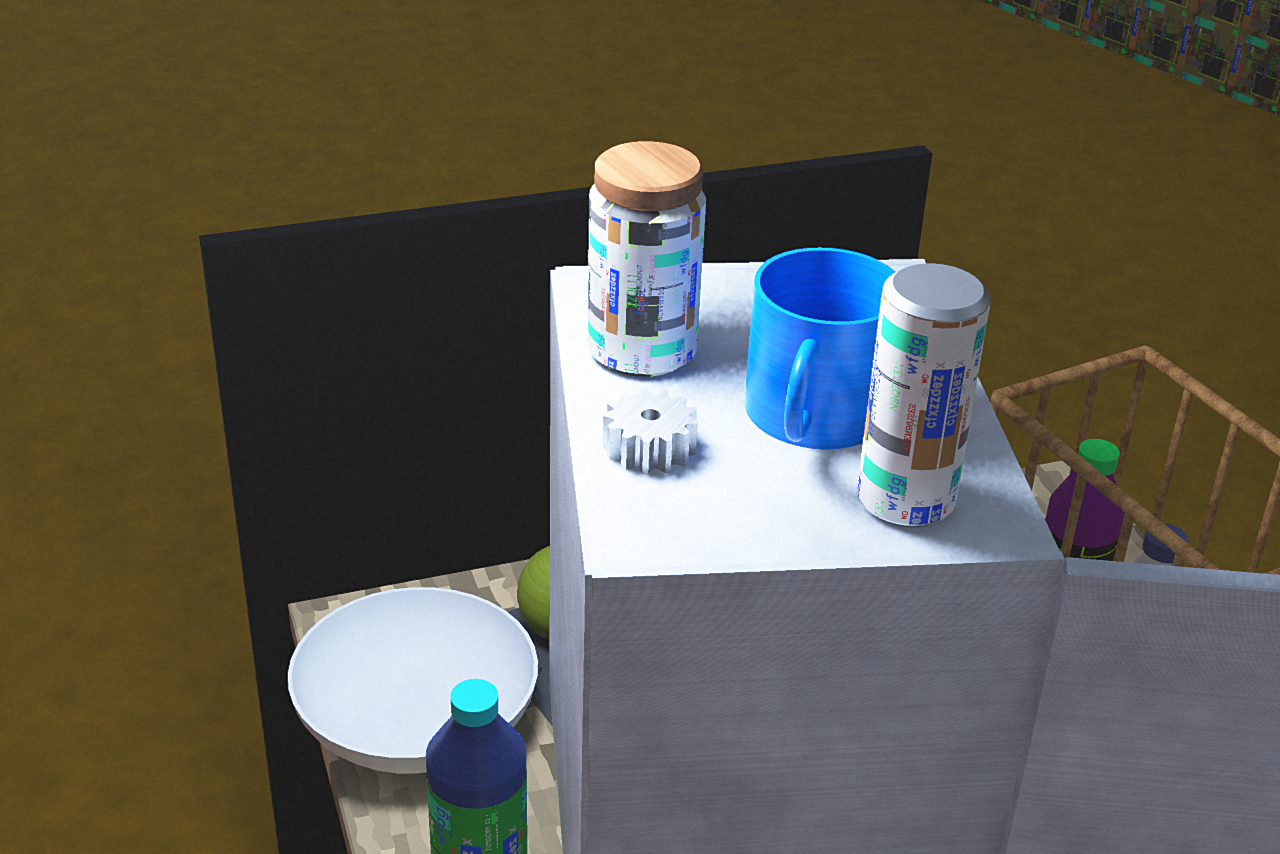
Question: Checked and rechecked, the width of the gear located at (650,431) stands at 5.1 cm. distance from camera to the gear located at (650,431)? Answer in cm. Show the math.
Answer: Actual size = 5.1 cm, as given
Edges: (603, 429), (696, 433)
Size in pixels = √((696 − 603)² + (433 − 429)²) = 93 px
Focal length ≈ 1740 px
Depth = focal length × actual size / size in pixels = 1740 × 5.1 / 93 = 95.4 cm
